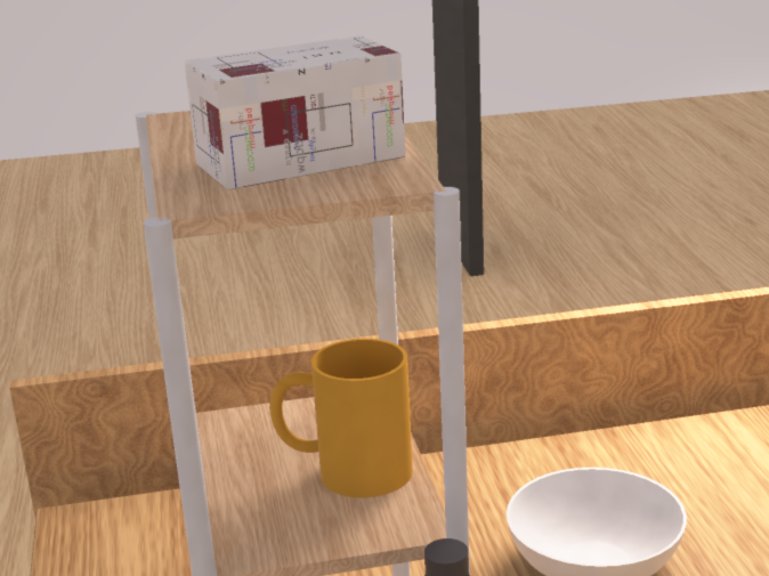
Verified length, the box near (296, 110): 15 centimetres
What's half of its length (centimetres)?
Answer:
7.5 centimetres.
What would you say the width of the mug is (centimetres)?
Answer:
11.6 centimetres.
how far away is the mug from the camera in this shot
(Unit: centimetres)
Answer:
103.4 centimetres.
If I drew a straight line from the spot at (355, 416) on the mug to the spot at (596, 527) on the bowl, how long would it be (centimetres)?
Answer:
57.1 centimetres.
